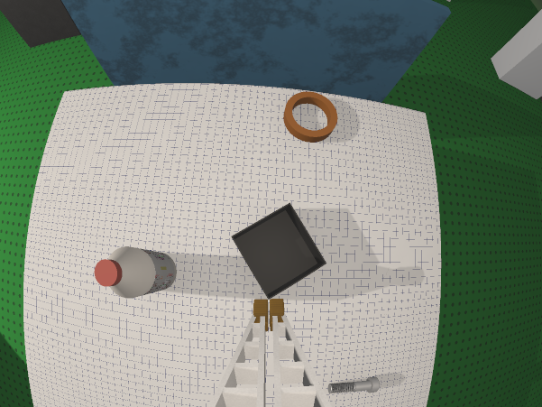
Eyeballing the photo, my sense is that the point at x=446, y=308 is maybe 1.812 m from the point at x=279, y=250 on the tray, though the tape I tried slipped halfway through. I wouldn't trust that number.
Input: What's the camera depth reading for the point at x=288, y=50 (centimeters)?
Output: 64.7 cm
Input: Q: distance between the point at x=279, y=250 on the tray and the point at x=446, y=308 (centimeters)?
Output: 110.3 cm
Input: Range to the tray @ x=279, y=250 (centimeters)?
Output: 46.6 cm
